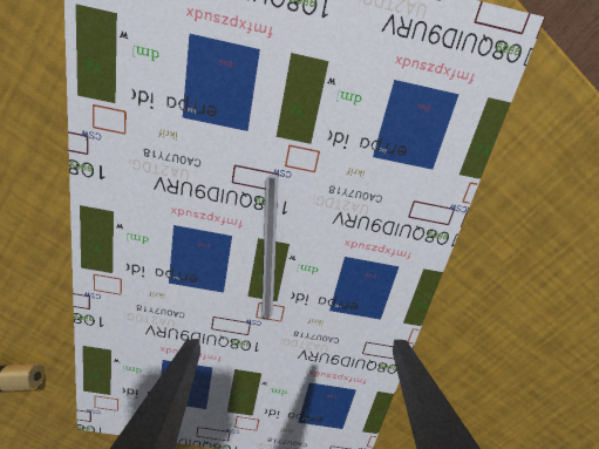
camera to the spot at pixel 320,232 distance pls The depth of the spot at pixel 320,232 is 167 mm.
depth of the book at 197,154 The camera is separated from the book at 197,154 by 154 mm.
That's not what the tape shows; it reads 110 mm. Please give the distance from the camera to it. The book at 197,154 is at a depth of 110 mm.
